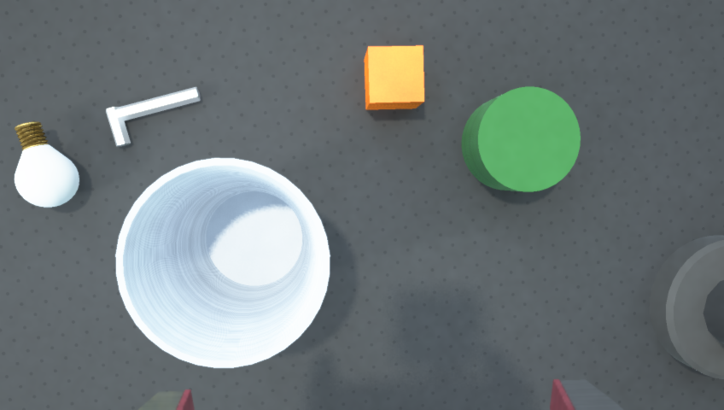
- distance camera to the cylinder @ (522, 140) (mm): 300
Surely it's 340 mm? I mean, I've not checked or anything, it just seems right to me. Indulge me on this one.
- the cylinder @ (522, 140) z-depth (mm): 300
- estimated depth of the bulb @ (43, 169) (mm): 292
